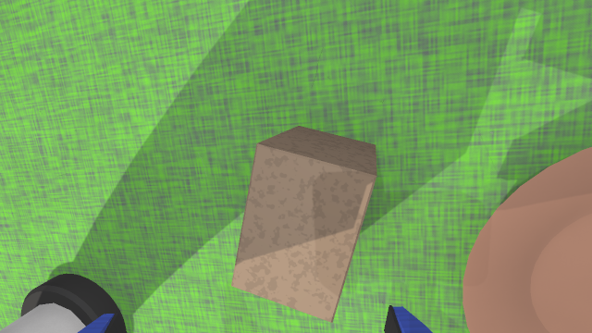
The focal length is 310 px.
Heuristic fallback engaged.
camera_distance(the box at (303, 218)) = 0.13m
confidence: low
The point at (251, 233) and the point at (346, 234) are 0.039m apart.
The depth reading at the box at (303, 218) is 0.118m.
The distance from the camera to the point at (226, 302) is 0.226m.
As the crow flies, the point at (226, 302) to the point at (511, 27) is 0.242m.
